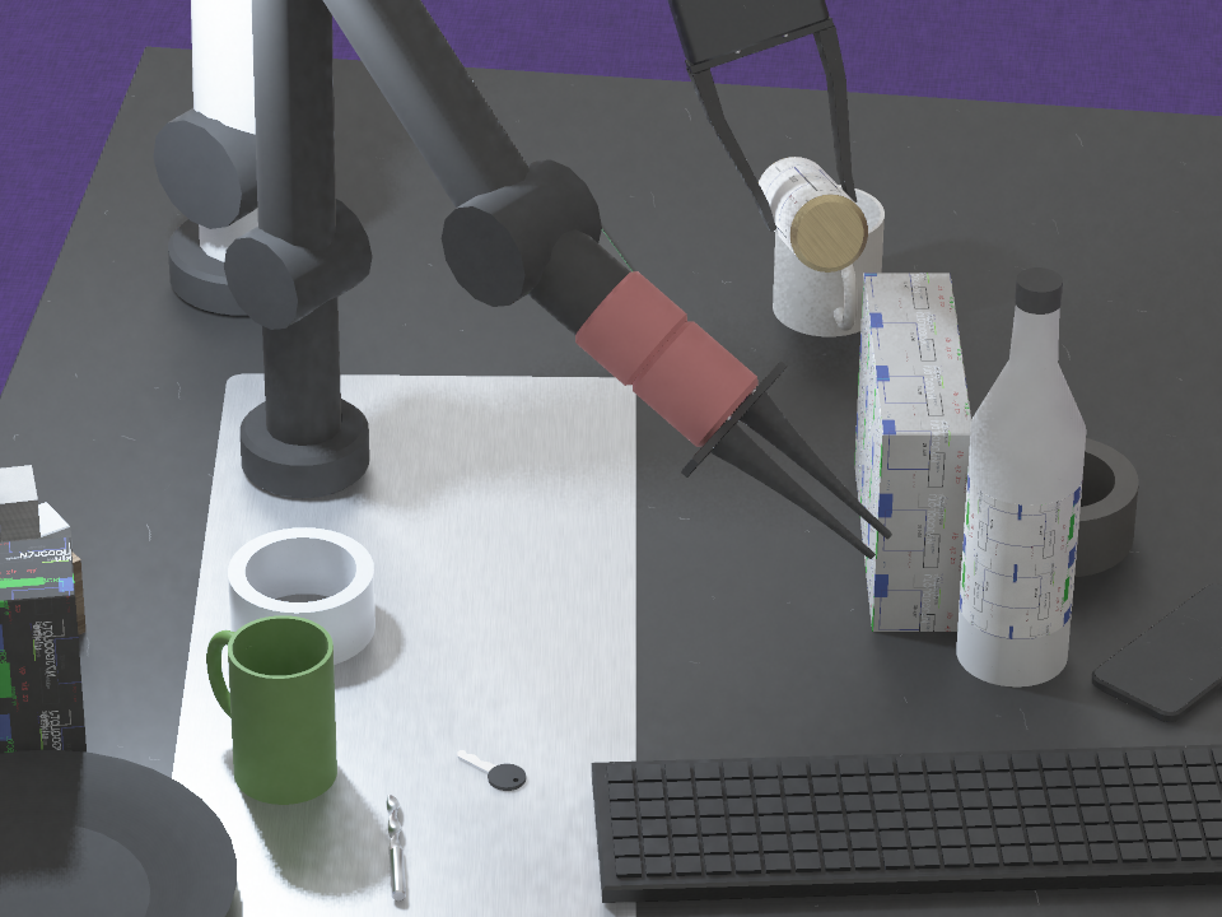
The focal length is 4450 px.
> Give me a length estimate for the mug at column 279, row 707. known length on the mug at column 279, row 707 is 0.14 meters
0.14 meters.
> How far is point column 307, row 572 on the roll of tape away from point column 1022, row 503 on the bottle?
0.58 meters.
